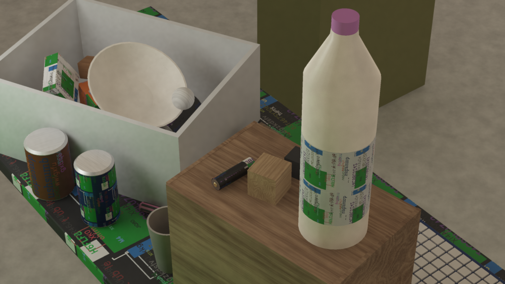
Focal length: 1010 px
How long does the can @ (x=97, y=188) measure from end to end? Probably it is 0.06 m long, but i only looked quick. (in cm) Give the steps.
Depth ≈ 167.1 cm
Edge pixels: (92, 150), (103, 226)
Span in the image = √((103 - 92)² + (226 - 150)²) = 77 px
True span = depth · span in the image / focal length = 167.1 · 77 / 1010 = 12.7 cm
